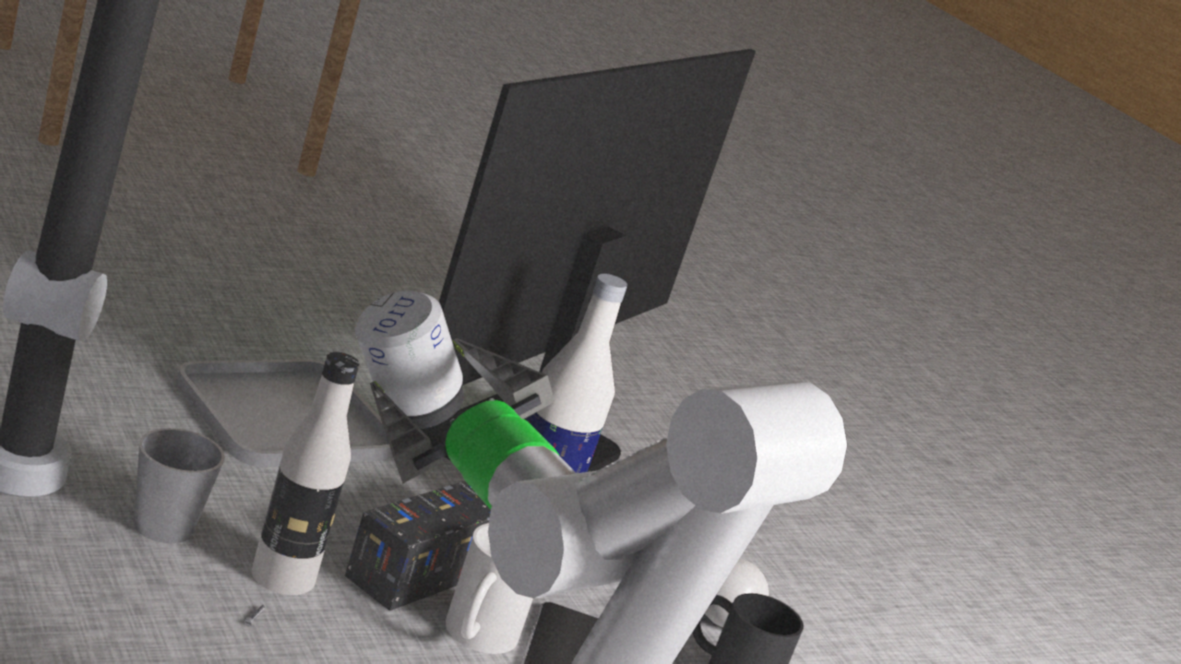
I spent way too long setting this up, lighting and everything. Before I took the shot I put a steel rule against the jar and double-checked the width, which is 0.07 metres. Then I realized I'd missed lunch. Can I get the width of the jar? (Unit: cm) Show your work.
Actual size = 7.0 cm (as stated)
Answer: 7.0 cm
